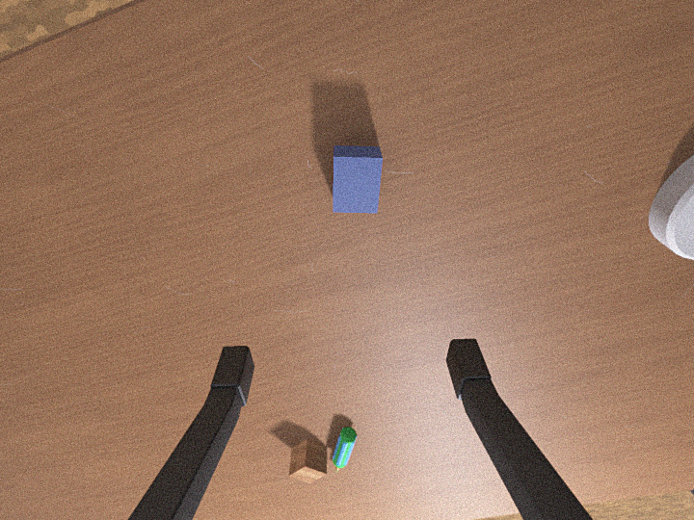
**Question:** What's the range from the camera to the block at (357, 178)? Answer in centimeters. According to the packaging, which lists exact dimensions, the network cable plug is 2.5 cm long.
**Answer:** 21.3

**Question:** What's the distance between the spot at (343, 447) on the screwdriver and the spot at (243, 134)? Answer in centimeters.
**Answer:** 35.8

